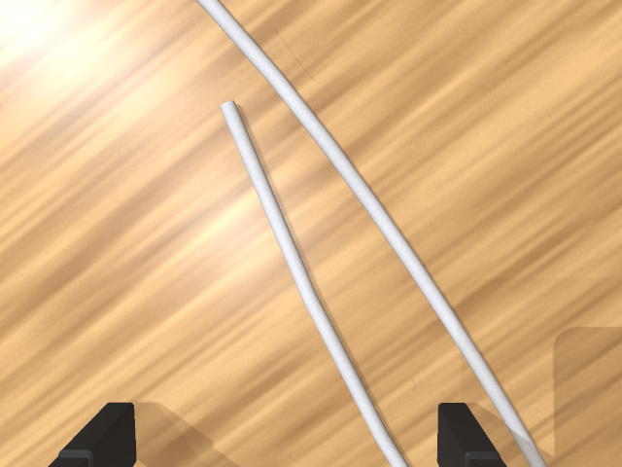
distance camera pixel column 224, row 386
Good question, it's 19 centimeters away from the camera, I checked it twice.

19 centimeters

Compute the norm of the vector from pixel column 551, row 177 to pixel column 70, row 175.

about 18.6 centimeters

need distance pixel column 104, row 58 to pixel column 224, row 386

about 13.6 centimeters

